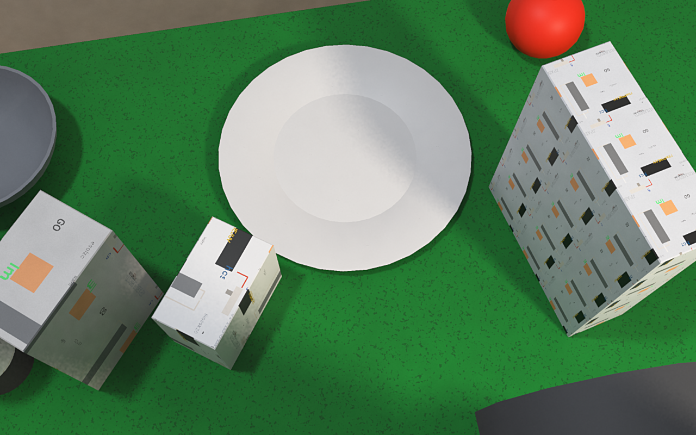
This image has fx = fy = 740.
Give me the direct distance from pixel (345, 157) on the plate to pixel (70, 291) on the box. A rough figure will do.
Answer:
Just about 11 in.
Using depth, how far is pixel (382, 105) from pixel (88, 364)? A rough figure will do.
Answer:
Estimated: 14 in.
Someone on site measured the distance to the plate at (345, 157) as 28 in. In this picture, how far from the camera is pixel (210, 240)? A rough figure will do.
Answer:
The camera is 23 in from pixel (210, 240).
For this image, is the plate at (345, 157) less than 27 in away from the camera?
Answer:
No
